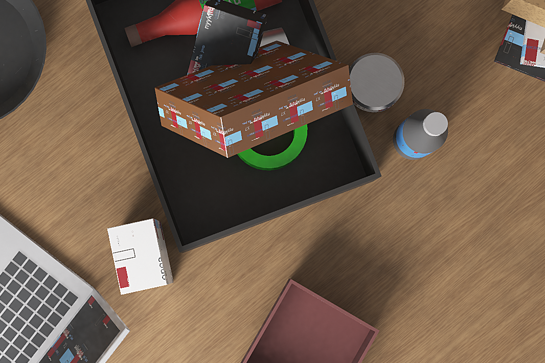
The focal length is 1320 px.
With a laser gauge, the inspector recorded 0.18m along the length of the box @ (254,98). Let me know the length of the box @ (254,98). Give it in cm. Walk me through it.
Real size ≈ 18.0 cm (given)
There's nothing to calculate: the length is 18.0 cm.
